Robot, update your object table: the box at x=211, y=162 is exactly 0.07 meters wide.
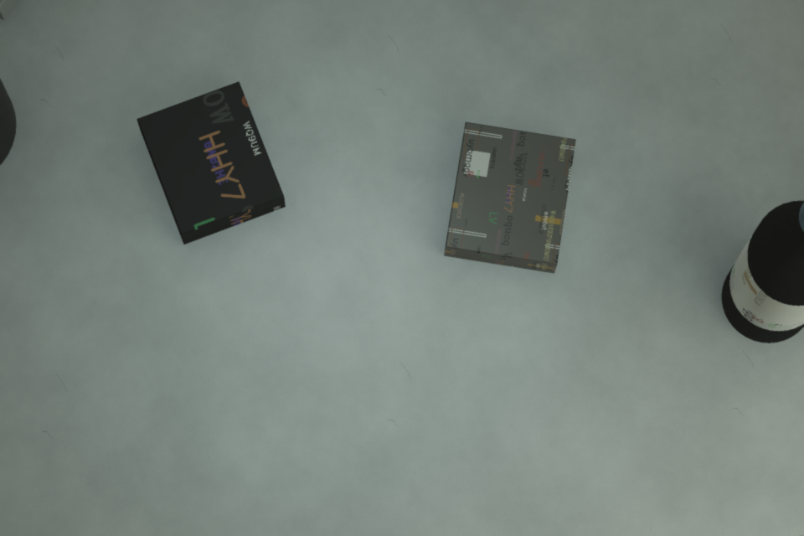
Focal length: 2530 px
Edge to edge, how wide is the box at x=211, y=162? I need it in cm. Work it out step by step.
Physical size = 7.0 cm (your figure)
There's nothing to calculate: the width is 7.0 cm.
